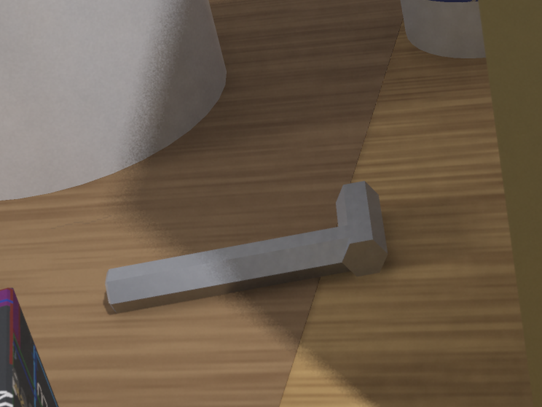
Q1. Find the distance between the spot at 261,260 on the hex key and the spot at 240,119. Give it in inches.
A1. about 3 in

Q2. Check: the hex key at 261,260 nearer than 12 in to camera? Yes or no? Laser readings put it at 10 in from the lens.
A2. yes

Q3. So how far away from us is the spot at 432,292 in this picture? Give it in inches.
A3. about 10 in

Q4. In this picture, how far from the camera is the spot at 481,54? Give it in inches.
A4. about 13 in

